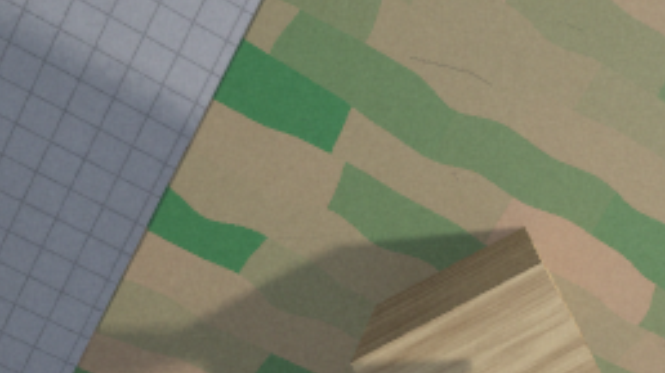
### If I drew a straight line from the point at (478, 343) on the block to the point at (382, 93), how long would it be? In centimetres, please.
9.8 cm

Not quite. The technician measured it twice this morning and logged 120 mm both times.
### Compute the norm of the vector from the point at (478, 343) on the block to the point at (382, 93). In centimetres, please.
12 cm

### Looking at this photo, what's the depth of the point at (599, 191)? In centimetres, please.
26.3 cm

